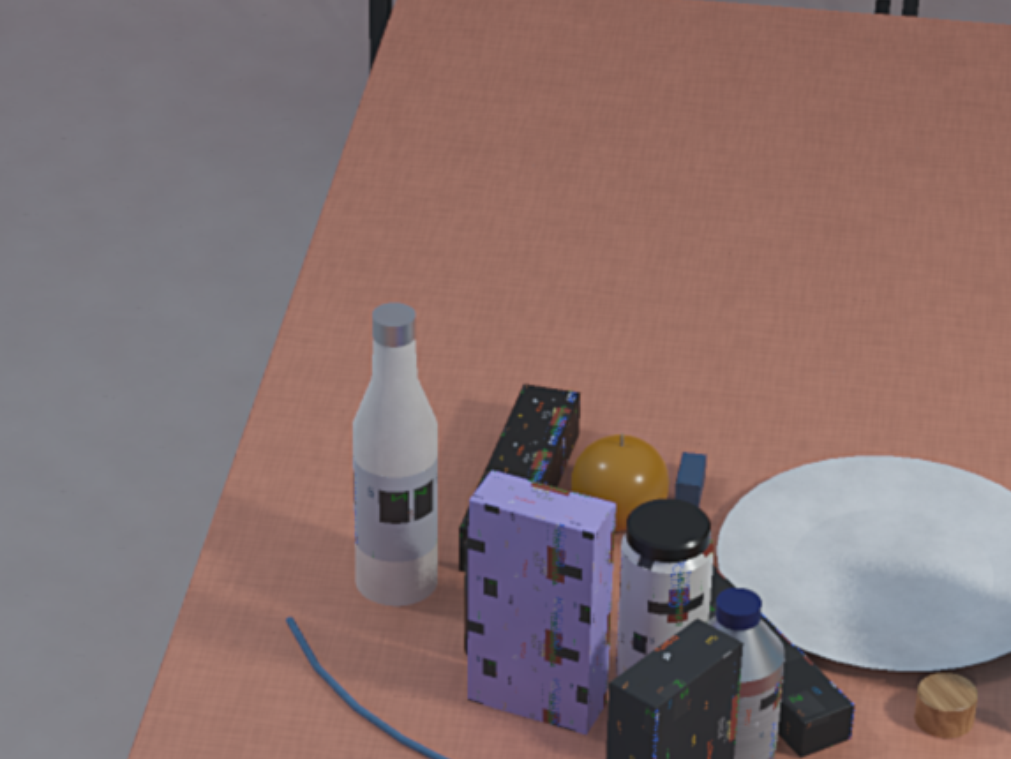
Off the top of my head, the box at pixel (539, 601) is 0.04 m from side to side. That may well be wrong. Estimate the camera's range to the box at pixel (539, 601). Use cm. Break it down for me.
Physical size ≈ 10.0 cm
Opposite edges: (467, 599), (610, 605)
Size in pixels = √((610 − 467)² + (605 − 599)²) = 143 px
Focal length ≈ 3140 px
Distance = focal length × physical size ÷ size in pixels = 3140 × 10.0 ÷ 143 = 219.6 cm
